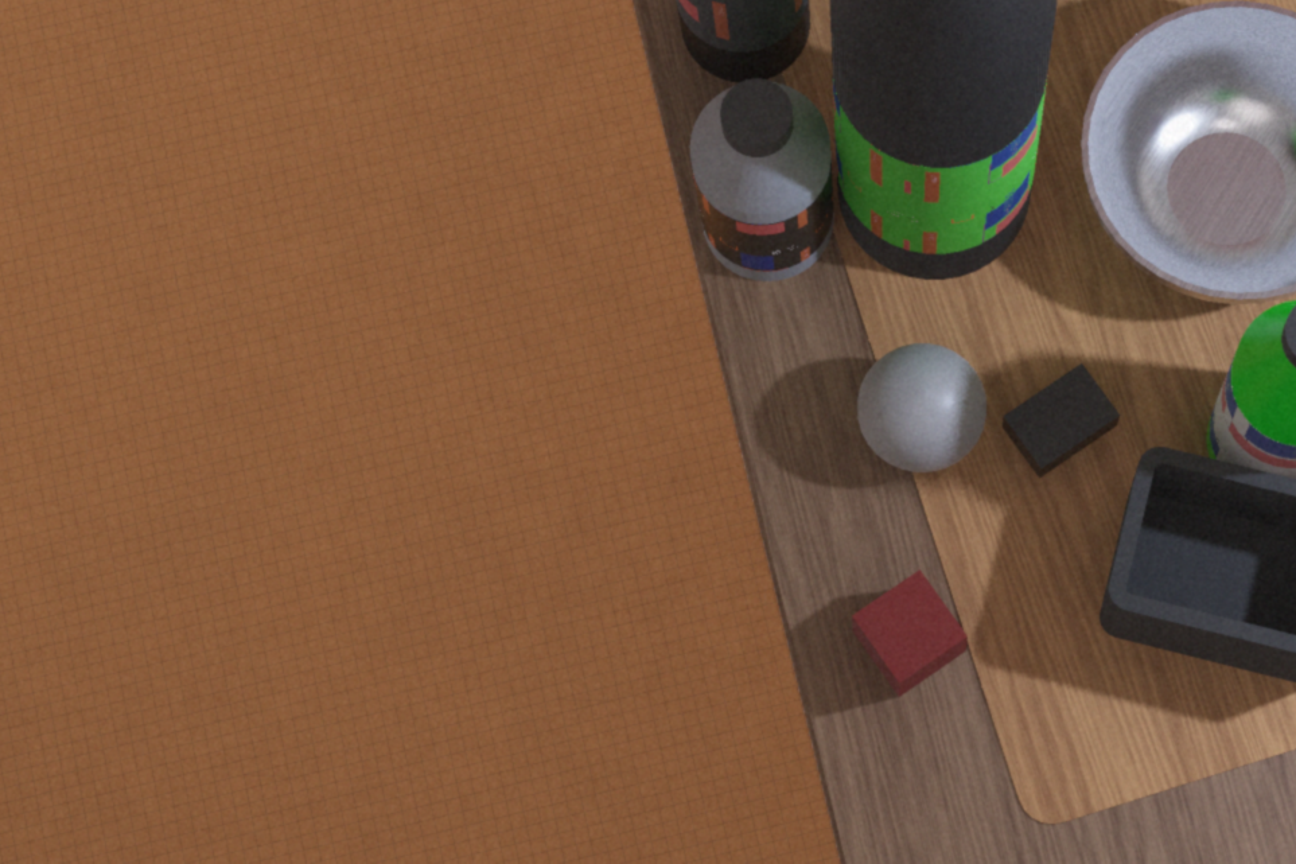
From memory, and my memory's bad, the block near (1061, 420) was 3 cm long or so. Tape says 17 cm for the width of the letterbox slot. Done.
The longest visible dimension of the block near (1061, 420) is 4 cm.
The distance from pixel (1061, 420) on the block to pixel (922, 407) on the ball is 7 cm.
